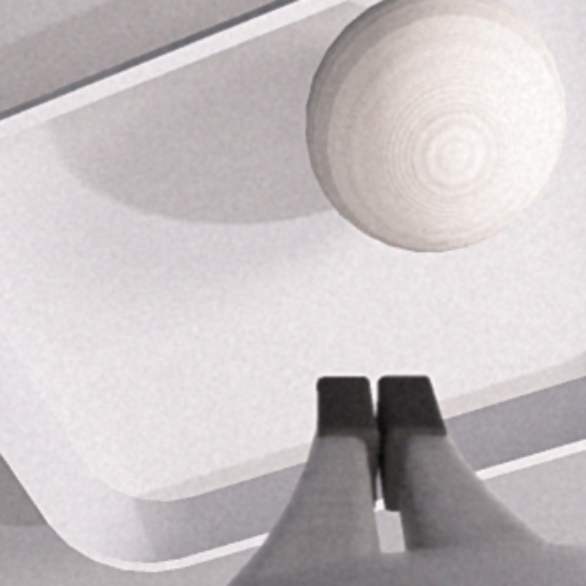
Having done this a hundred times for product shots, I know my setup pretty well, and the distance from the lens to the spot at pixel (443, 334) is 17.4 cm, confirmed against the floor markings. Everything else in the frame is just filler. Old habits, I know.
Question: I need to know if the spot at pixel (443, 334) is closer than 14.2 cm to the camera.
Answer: no

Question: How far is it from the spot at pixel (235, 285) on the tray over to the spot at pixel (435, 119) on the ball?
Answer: around 7.1 cm

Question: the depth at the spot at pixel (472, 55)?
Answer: around 11.1 cm

